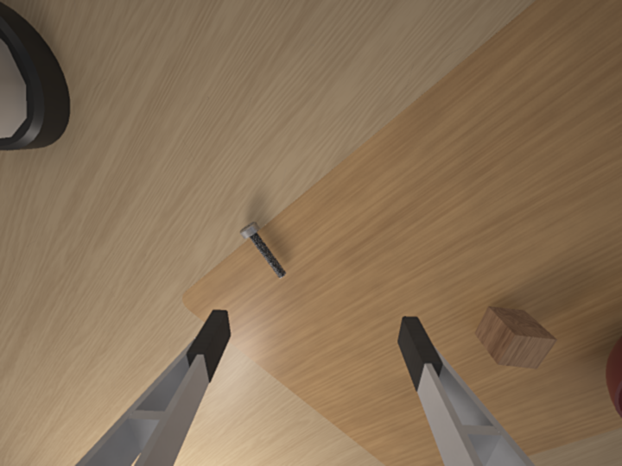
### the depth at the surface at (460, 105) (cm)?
Measured from the camera, the surface at (460, 105) is 15.7 cm away.

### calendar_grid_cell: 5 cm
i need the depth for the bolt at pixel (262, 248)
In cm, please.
The camera sees the bolt at pixel (262, 248) at a depth of 19.4 cm.

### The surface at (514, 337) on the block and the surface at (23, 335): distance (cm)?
From the surface at (514, 337) on the block to the surface at (23, 335) it is 47.8 cm.

